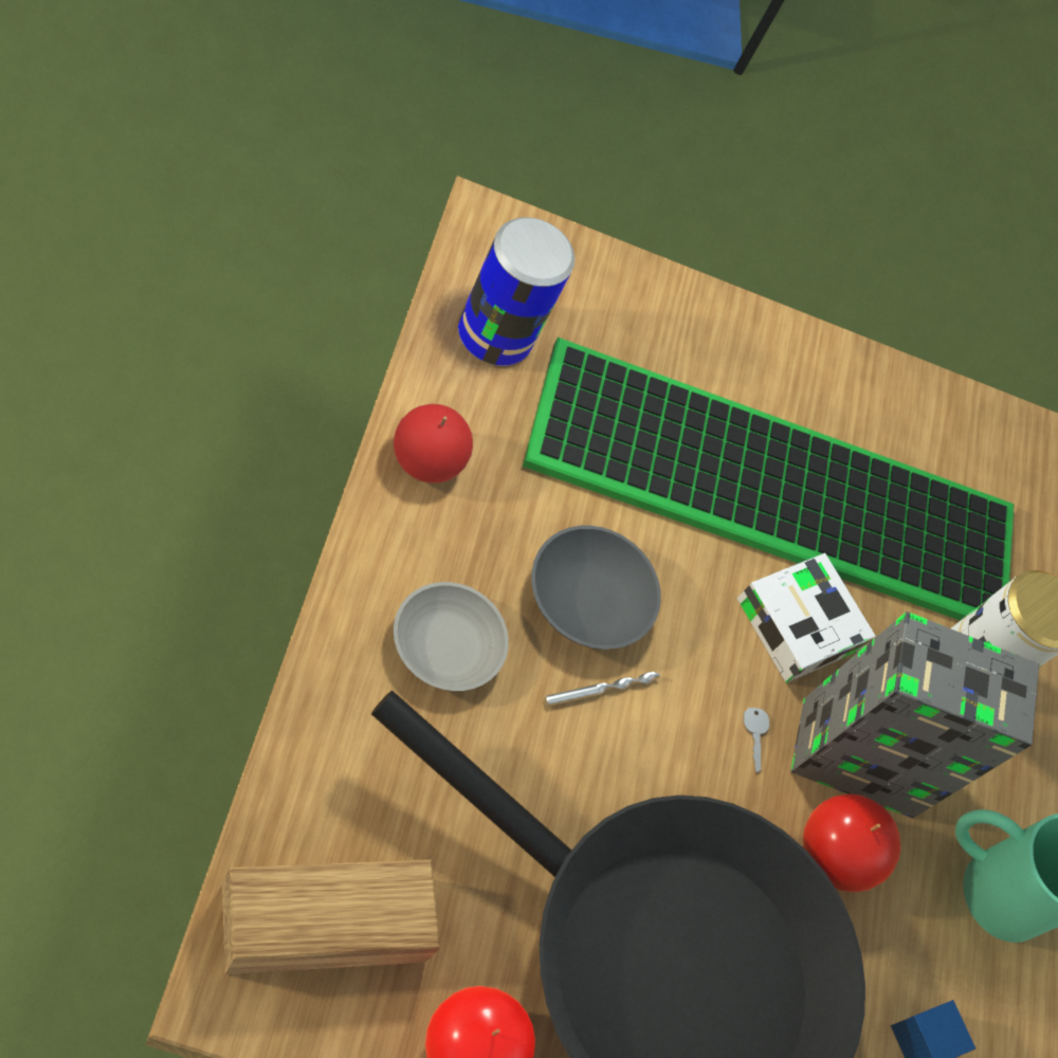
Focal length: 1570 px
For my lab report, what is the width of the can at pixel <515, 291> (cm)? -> ~6 cm
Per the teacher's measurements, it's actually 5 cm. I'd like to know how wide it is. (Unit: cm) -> 5 cm
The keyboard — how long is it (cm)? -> ~34 cm
